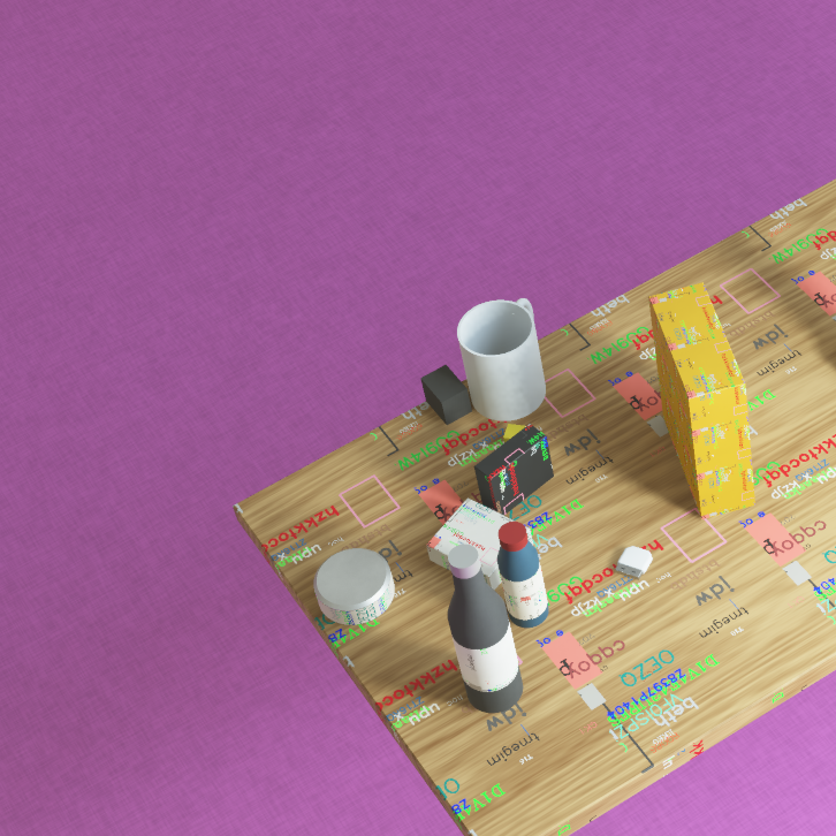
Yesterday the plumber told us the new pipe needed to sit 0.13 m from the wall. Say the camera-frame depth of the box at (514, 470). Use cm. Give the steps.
True span: about 9.4 cm
Edges: (481, 497), (547, 445)
Span in the image = sqrt((547 - 481)^2 + (497 - 445)^2) = 84 px
Focal length: about 2300 px
Distance from the camera = focal length * true span / span in the image = 2300 * 9.4 / 84 = 257.4 cm
